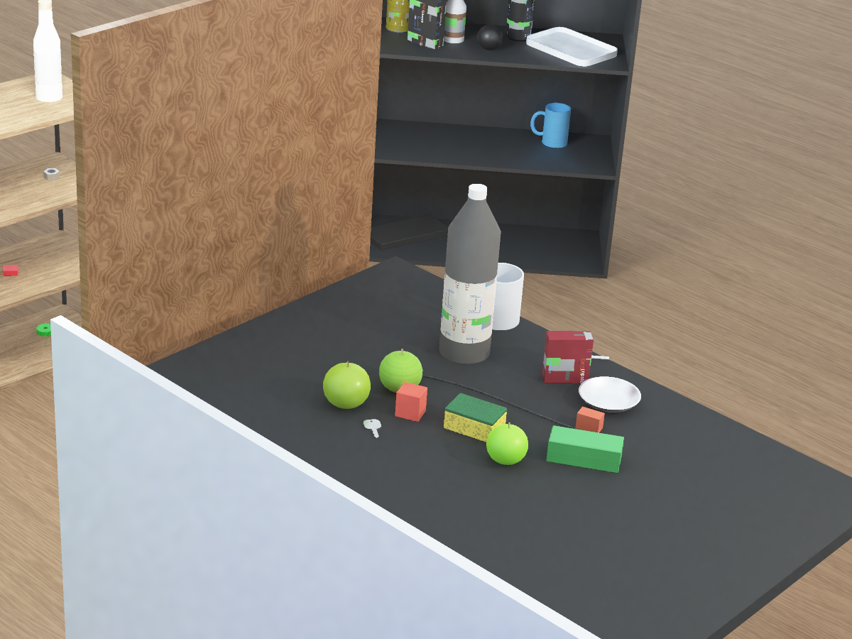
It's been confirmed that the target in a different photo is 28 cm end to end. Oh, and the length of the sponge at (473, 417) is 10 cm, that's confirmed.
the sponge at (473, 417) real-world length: 10 cm
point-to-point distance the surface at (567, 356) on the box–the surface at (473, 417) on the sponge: 27 cm
